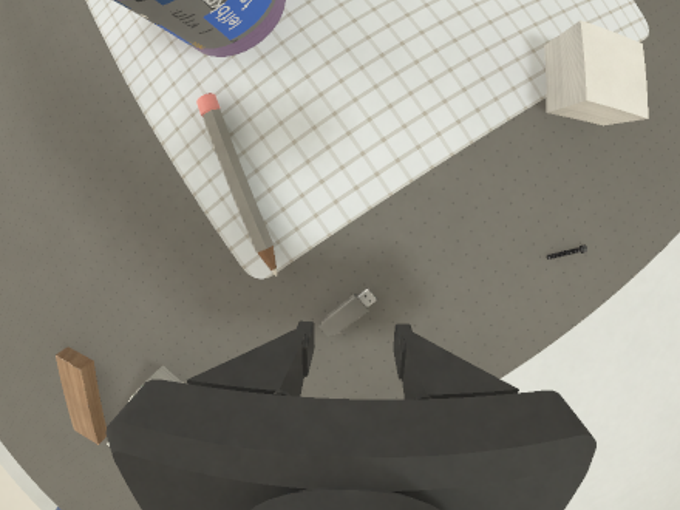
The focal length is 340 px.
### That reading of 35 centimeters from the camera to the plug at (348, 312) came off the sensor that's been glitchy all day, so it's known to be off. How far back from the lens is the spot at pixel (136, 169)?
Approx. 18 centimeters

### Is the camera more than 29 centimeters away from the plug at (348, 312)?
No

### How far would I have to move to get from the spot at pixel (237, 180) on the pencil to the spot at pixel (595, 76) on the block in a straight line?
Approx. 17 centimeters

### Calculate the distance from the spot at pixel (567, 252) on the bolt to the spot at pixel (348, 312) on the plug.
Approx. 12 centimeters

